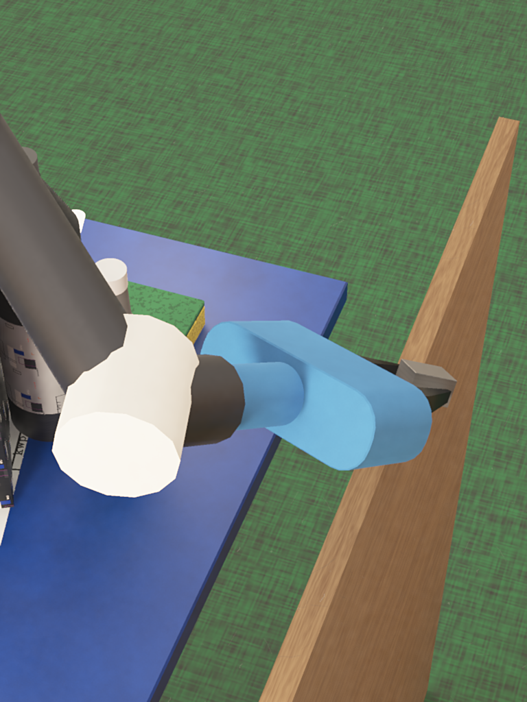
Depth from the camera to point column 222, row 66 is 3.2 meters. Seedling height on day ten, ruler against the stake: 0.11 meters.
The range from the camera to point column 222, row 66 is 3.2 meters.
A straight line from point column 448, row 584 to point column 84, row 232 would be 0.9 meters long.
